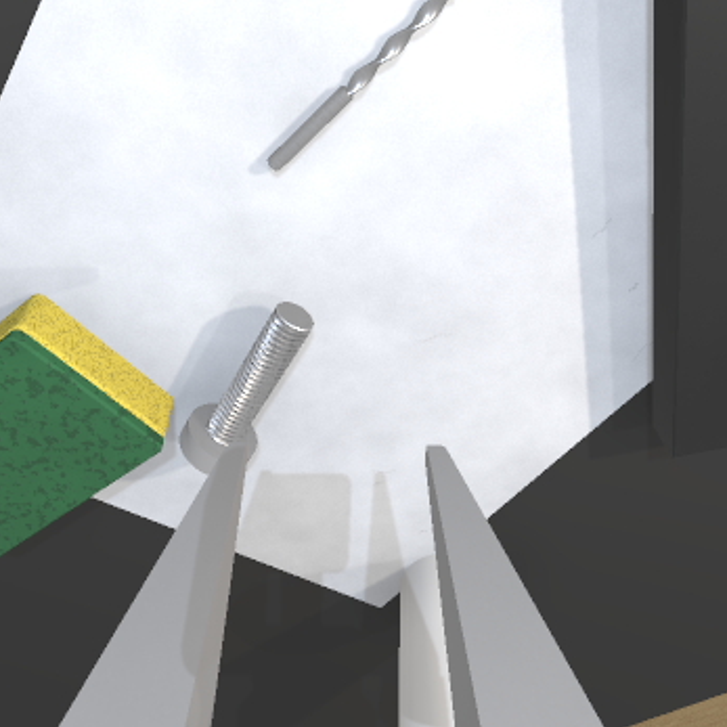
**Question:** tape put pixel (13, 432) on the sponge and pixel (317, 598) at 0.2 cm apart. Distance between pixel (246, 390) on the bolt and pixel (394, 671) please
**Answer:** 0.257 meters

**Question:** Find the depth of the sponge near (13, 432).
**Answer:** 0.257 meters

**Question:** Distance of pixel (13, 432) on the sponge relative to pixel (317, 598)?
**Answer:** I think there's been a mix-up: it looks like 0.197 meters, not 0.2 cm.

